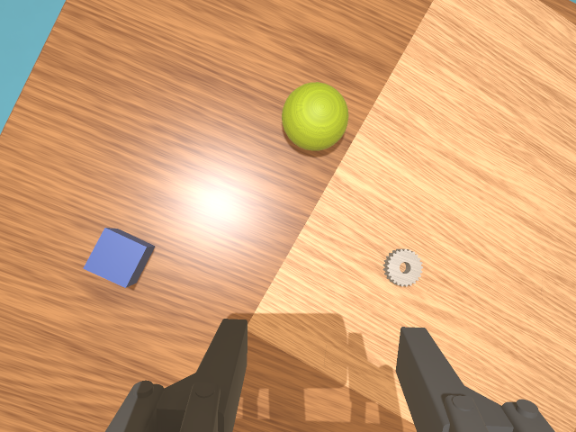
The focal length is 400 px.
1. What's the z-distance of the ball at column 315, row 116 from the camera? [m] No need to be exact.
0.32 m from the camera.
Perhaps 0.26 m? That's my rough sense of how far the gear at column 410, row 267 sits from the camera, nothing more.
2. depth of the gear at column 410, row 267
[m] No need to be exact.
The camera is 0.37 m from the gear at column 410, row 267.
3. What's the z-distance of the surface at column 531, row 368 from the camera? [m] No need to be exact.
0.39 m from the camera.
